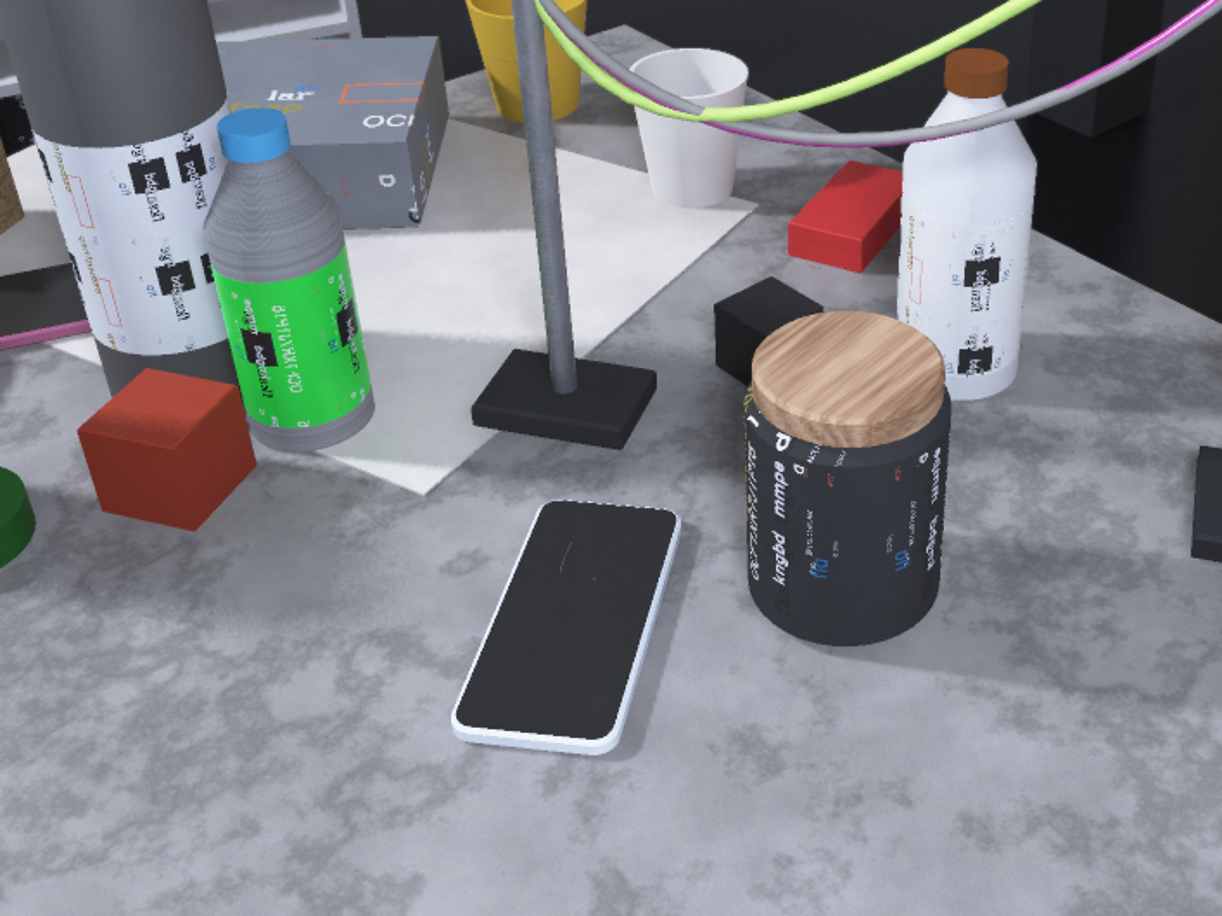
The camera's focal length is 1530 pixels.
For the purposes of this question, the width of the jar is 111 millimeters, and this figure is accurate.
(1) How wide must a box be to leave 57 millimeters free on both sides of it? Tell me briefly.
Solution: It works out to 225 millimeters.
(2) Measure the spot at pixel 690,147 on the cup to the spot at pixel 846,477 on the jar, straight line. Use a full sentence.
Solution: The Euclidean distance from the spot at pixel 690,147 on the cup to the spot at pixel 846,477 on the jar measures 526 millimeters.
